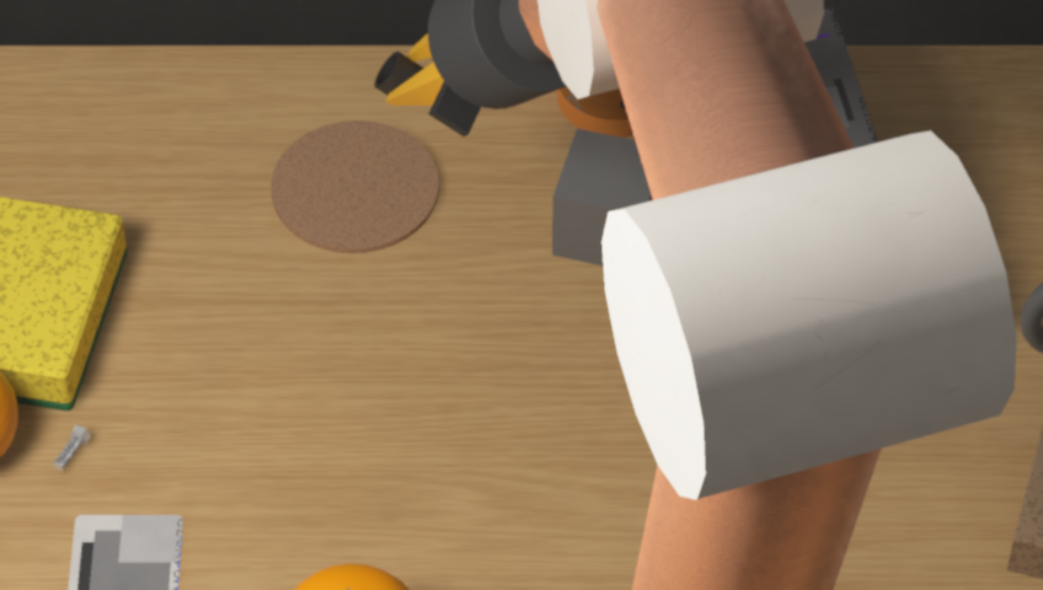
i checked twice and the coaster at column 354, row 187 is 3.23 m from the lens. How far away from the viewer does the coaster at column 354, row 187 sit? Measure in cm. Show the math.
Distance from the camera = 323.0 cm (as stated)
So the depth is 323.0 cm.
